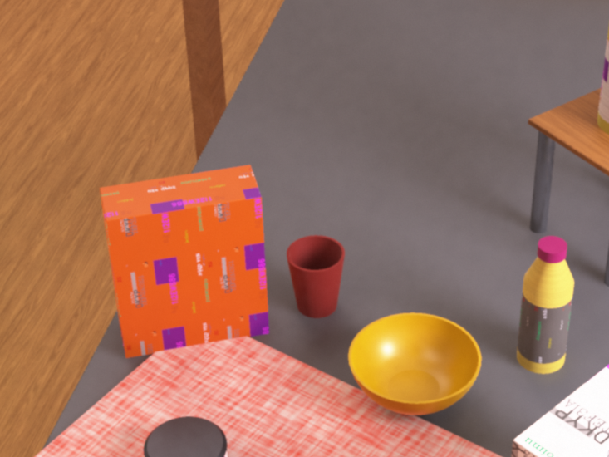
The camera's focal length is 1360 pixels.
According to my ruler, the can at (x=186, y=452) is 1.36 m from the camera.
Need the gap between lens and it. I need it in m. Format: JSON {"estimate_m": 1.36}
